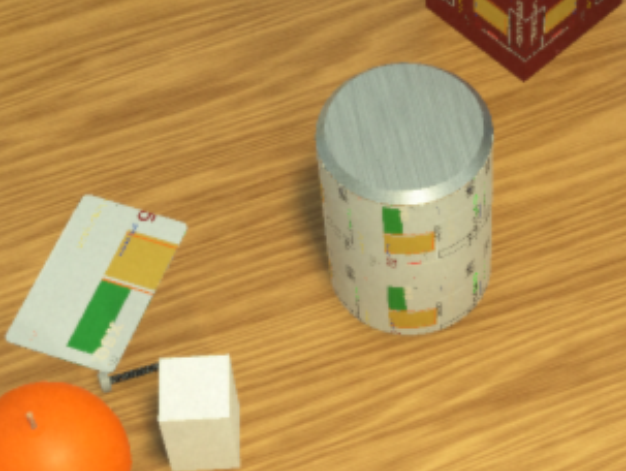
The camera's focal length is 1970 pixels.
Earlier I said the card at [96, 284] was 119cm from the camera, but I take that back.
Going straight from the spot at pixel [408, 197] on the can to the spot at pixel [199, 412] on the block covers 13cm.
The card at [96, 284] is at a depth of 92cm.
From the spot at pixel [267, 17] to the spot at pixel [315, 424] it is 23cm.
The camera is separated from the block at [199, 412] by 82cm.
